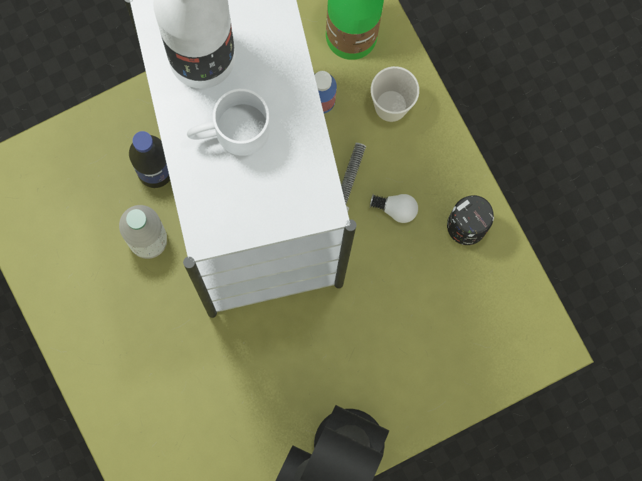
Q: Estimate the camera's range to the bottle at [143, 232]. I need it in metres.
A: 2.55
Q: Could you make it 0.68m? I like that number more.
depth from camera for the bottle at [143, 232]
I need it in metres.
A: 2.55
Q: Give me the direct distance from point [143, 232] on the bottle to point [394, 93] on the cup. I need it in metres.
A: 0.51
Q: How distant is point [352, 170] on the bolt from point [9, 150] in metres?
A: 0.57
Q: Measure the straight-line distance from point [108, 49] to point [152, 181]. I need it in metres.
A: 0.86
